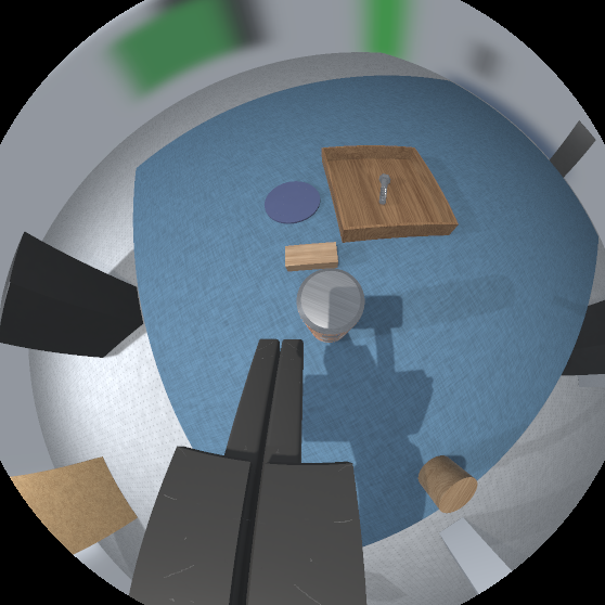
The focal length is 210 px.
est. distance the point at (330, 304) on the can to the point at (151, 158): 31.5 inches
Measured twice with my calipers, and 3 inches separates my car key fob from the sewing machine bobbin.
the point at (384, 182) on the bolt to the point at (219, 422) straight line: 18.8 inches
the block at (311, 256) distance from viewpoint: 11.5 inches
